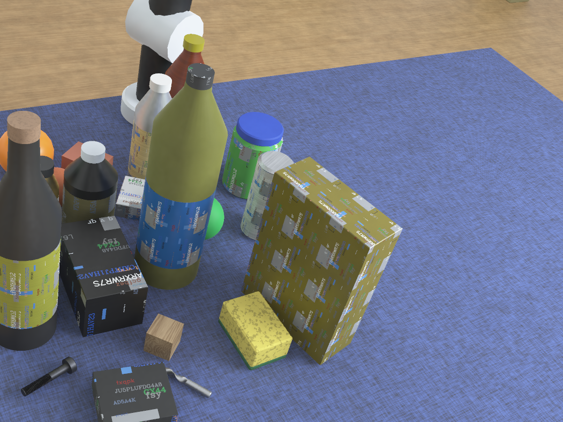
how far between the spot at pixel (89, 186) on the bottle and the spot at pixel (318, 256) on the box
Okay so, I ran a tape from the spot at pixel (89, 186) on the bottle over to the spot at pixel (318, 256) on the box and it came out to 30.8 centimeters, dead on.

30.8 centimeters

